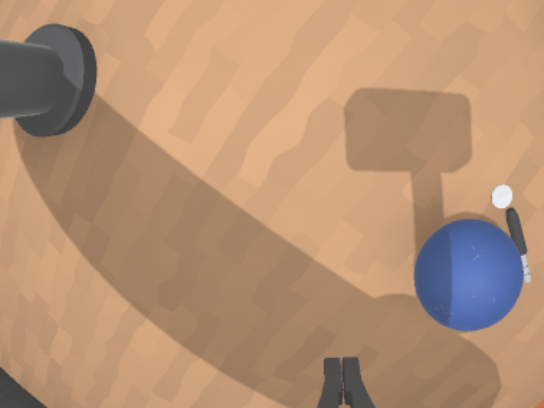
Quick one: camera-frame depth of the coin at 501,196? 21.4 cm
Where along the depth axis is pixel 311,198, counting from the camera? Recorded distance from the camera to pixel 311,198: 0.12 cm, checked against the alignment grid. About 23.7 cm, going by the photo. Is 0.12 cm a typo?
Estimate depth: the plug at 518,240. 21.3 cm
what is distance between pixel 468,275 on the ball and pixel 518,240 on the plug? 9 cm
